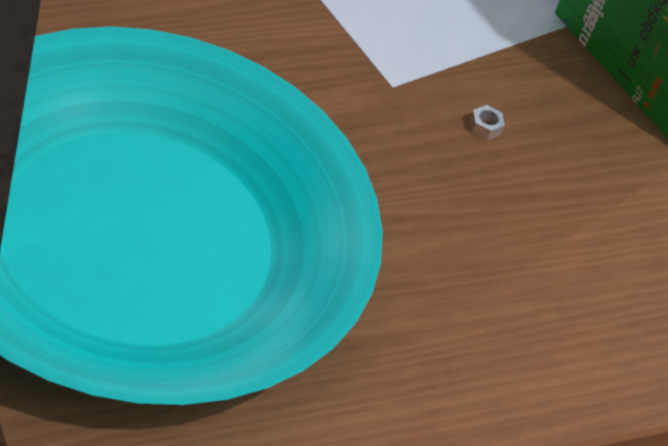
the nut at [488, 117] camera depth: 90 centimeters
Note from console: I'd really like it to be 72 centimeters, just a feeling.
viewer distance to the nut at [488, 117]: 90 centimeters
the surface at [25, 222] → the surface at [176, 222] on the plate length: 6 centimeters
